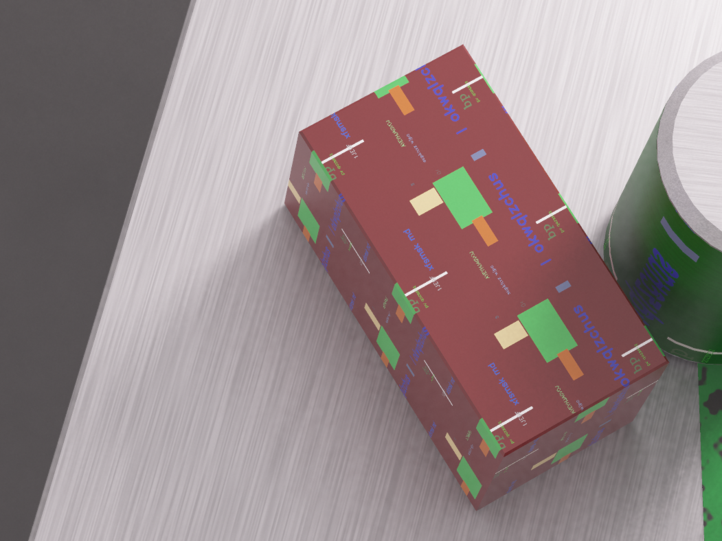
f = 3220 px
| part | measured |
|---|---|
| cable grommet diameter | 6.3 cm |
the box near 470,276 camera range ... 100.6 cm
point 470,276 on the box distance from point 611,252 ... 7.7 cm
